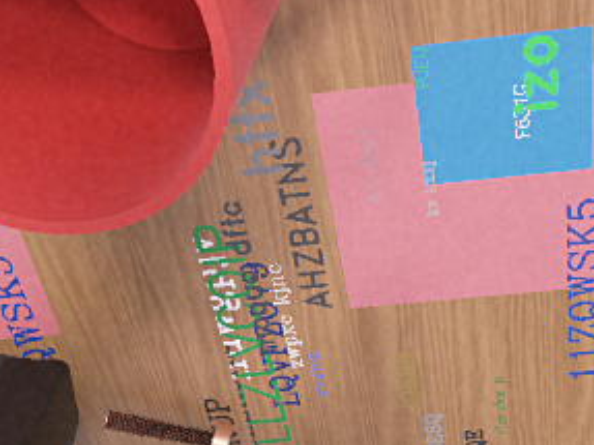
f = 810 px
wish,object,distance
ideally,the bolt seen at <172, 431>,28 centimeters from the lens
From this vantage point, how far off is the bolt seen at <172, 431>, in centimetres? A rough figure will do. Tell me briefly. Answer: 33 centimeters or so.
